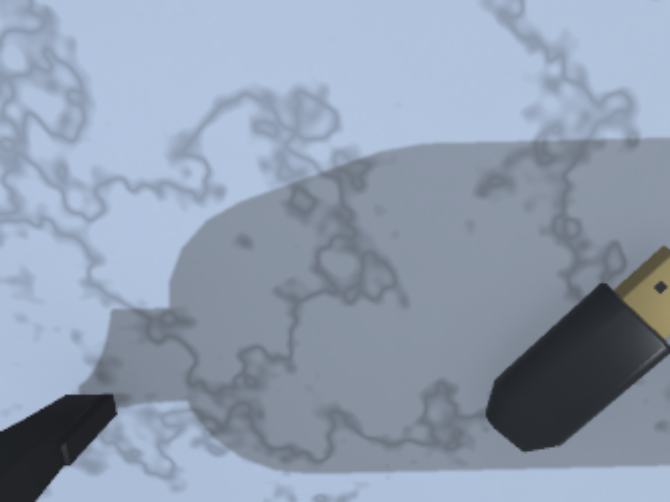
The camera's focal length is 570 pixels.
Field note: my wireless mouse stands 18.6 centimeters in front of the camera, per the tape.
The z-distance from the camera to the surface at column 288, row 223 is 10.5 centimeters.
